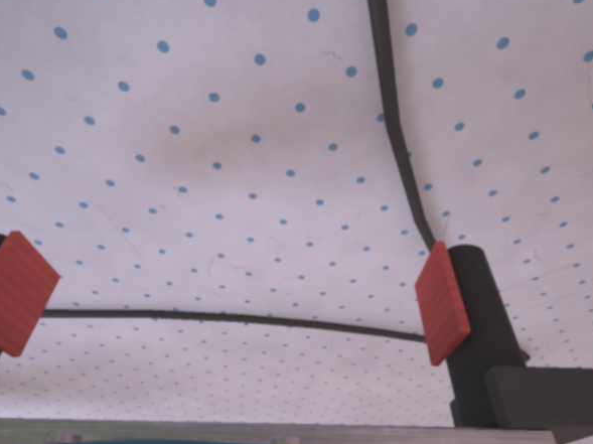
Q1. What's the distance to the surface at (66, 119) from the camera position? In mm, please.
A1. about 109 millimetres

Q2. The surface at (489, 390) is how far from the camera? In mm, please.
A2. about 72 millimetres

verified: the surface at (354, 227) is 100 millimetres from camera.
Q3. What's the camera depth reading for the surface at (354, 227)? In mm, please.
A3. 100 millimetres

